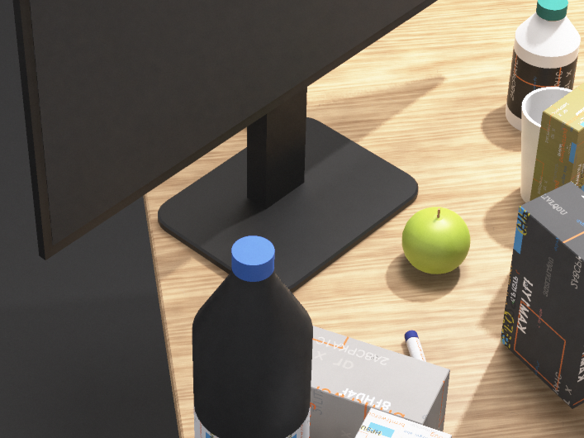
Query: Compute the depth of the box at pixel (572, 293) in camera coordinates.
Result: approximately 1.5 metres
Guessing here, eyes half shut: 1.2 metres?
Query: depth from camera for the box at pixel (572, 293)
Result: approximately 1.5 metres
